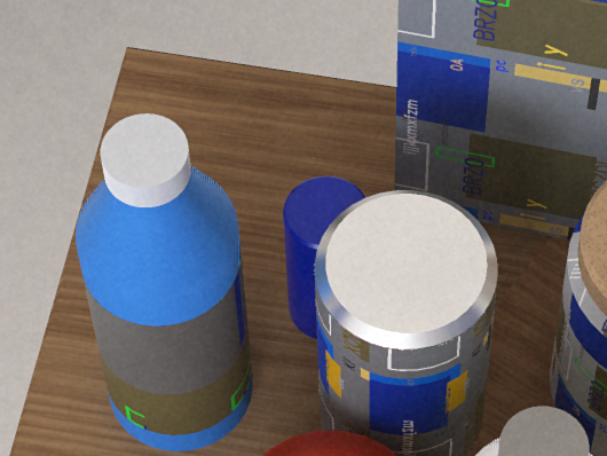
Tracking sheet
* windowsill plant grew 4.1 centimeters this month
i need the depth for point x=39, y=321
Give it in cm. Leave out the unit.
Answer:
194.7
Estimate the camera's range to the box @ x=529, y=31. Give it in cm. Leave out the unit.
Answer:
83.1
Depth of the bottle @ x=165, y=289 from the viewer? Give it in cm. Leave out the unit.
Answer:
79.6
